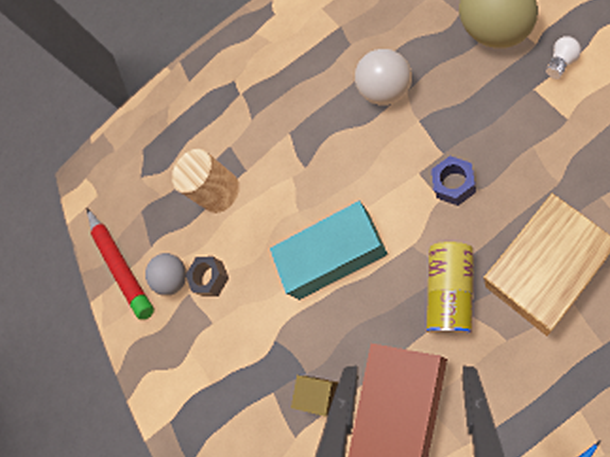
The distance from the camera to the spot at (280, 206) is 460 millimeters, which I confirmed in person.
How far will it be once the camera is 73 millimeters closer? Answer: 387 millimeters.
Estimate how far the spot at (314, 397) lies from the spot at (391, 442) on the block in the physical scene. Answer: 70 millimeters.
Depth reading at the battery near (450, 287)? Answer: 339 millimeters.
